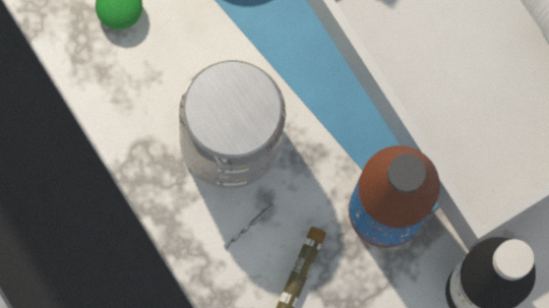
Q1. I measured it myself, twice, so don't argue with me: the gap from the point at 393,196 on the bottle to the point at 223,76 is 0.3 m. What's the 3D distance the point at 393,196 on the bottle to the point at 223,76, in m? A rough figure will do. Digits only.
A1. 0.3

